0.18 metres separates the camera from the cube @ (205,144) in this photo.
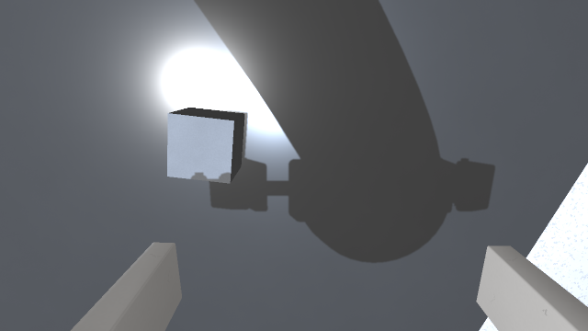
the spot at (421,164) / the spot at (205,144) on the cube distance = 0.143 metres
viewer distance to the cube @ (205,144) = 0.18 metres
